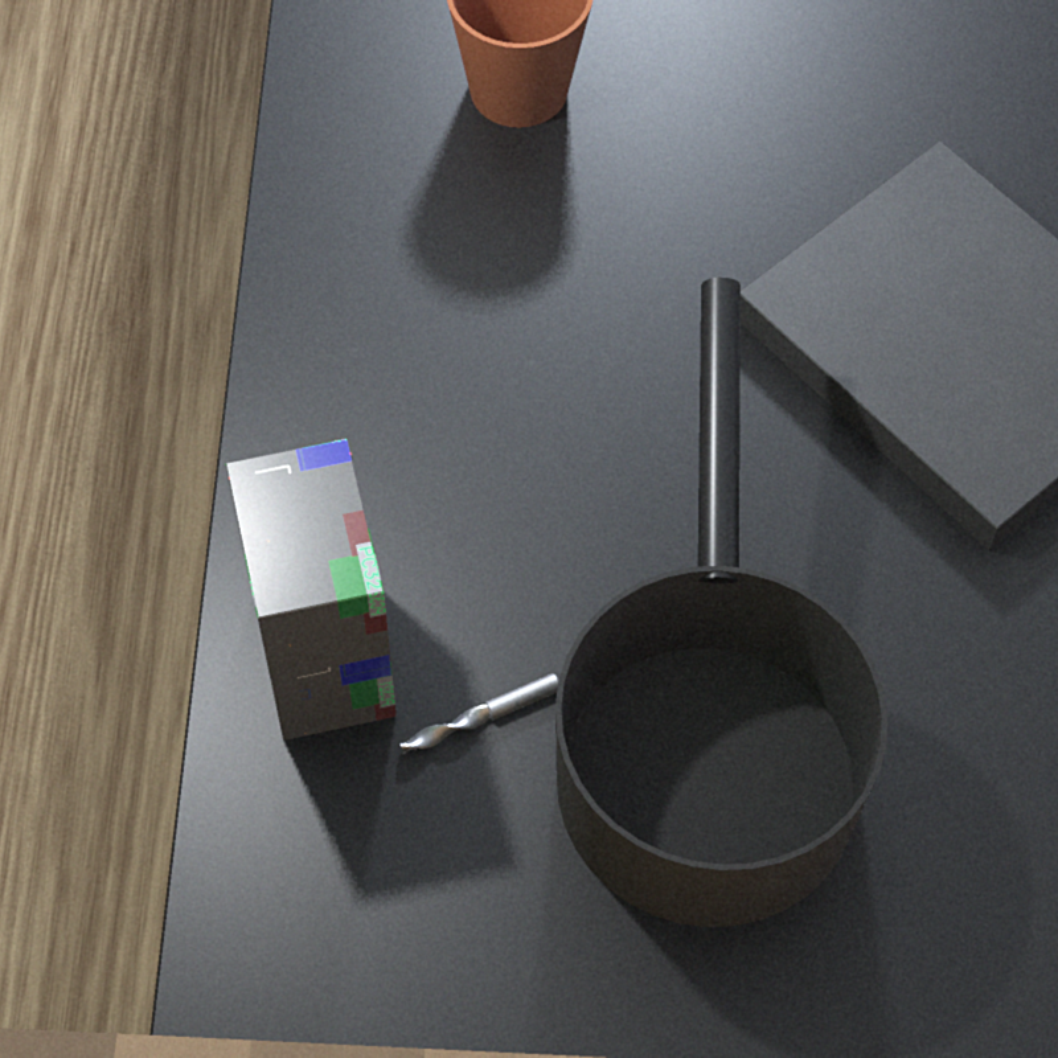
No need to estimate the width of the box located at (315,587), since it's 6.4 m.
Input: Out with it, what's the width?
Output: I think there's been a mix-up: it looks like 6.4 cm, not 6.4 m.
